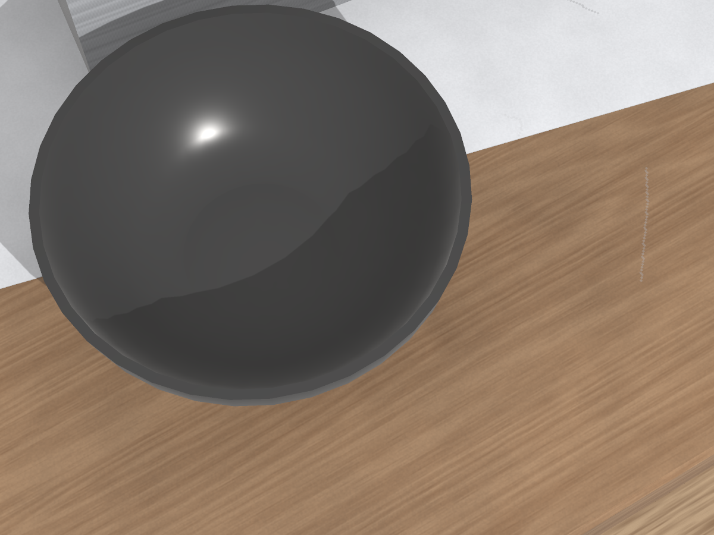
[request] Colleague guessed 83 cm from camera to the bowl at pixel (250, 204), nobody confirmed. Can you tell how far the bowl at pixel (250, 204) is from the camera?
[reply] ~44.2 cm
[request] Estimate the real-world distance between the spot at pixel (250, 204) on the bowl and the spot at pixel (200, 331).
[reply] ~4.6 cm
